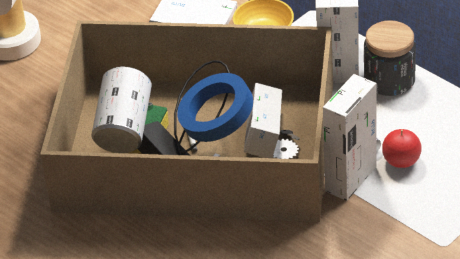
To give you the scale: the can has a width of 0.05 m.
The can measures 0.05 m across.
